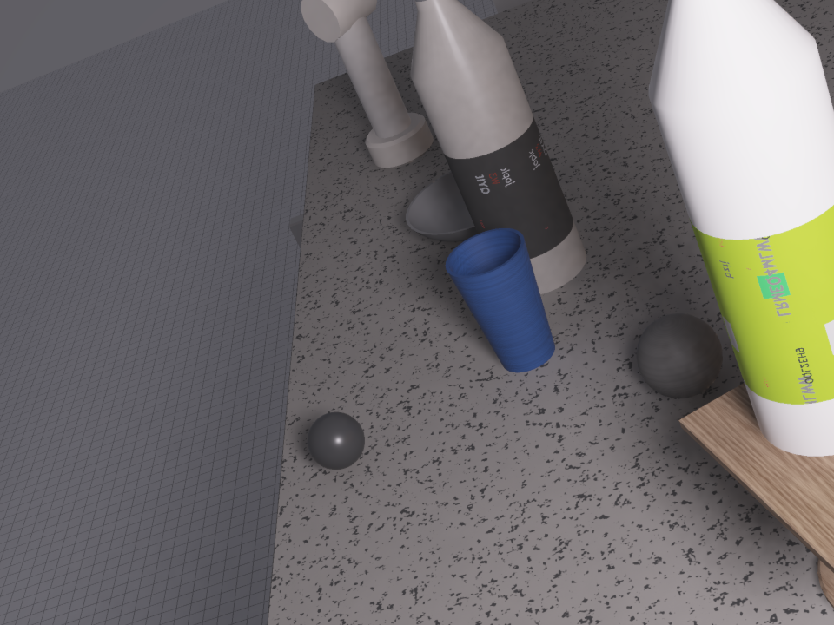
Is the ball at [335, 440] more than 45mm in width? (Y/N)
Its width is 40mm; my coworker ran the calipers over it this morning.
N.
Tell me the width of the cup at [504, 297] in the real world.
Around 51mm.
